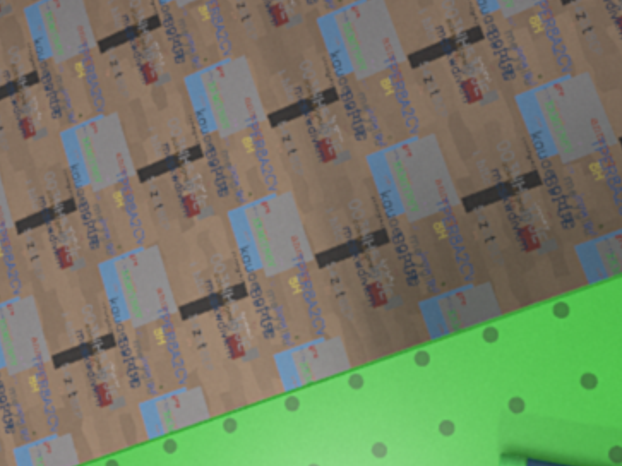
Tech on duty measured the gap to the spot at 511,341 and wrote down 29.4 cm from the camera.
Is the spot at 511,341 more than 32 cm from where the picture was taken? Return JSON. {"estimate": false}
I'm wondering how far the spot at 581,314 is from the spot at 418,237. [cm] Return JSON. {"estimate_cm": 67.3}
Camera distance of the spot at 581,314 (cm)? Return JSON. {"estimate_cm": 28.8}
